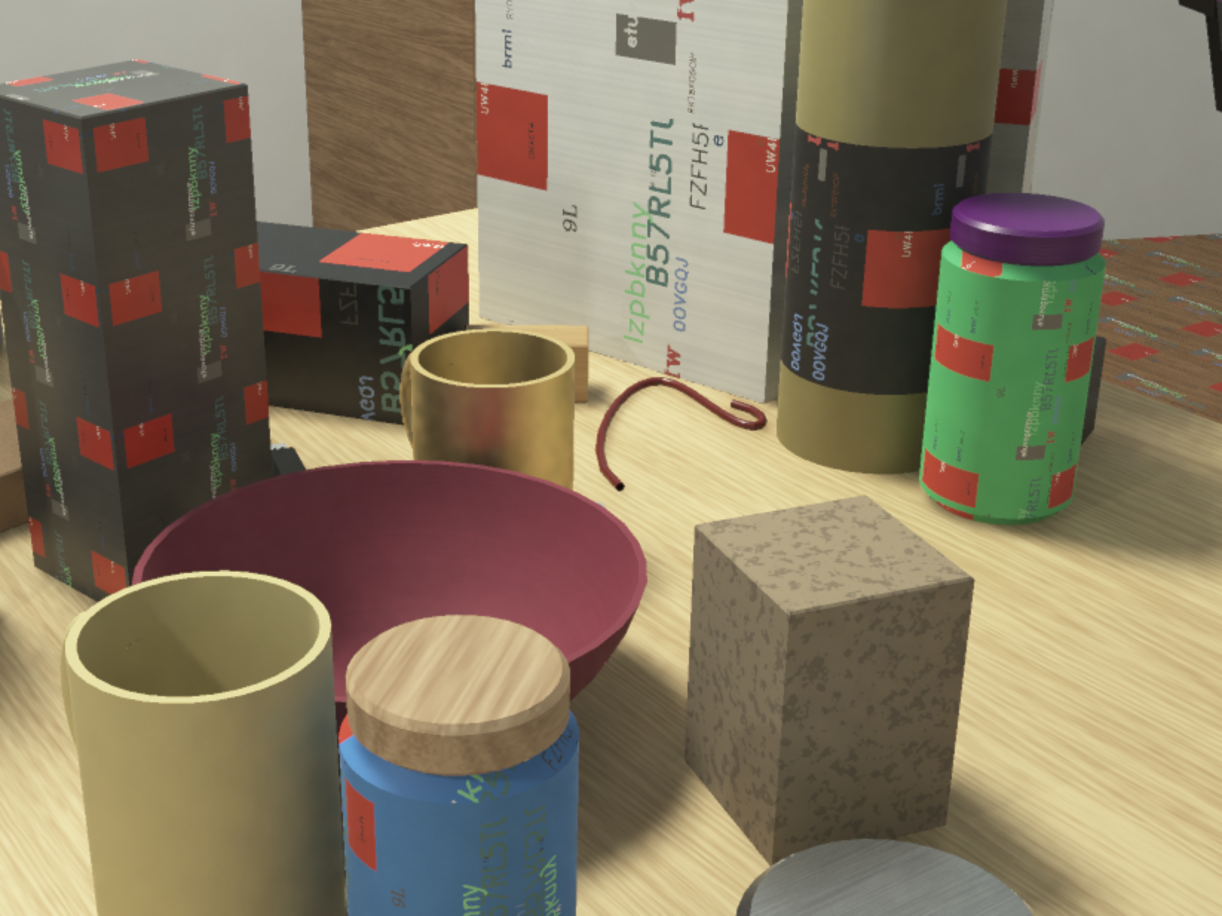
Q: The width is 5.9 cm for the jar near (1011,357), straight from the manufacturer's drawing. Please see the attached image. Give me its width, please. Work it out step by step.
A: Physical span = 5.9 cm (from the question)
Answer: 5.9 cm
